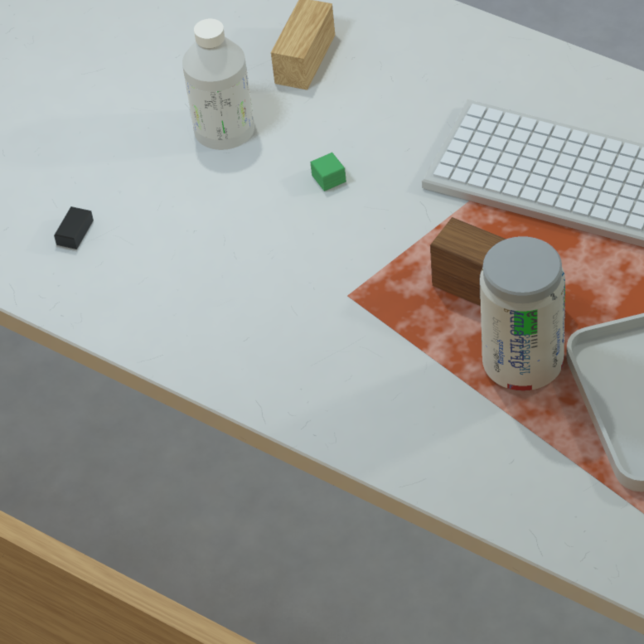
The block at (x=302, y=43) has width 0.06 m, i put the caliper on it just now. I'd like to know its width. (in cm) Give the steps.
Actual size: about 6.0 cm (given)
No estimate is needed, so the answer is 6.0 cm.
